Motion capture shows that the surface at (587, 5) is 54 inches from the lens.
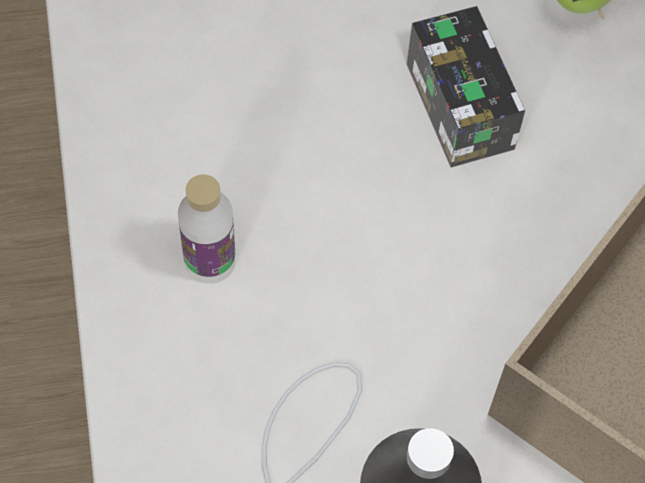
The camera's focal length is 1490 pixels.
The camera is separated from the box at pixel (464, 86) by 55.6 inches.
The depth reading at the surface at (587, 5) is 54 inches.
